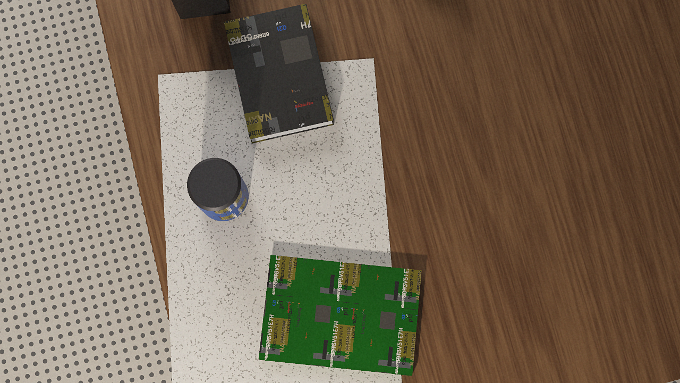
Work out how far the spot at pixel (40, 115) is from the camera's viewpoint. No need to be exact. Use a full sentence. The depth of the spot at pixel (40, 115) is 2.1 m.
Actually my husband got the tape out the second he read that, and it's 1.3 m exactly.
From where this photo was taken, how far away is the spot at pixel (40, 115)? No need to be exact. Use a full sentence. The z-distance from the camera to the spot at pixel (40, 115) is 1.3 m.
